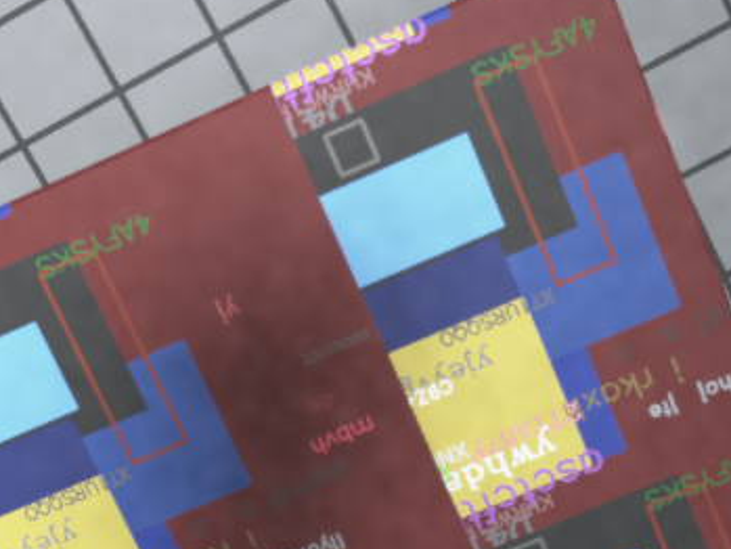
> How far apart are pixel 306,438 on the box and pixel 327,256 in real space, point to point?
approximately 0.029 m
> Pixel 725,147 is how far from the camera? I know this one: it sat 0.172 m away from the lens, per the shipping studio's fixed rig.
0.172 m
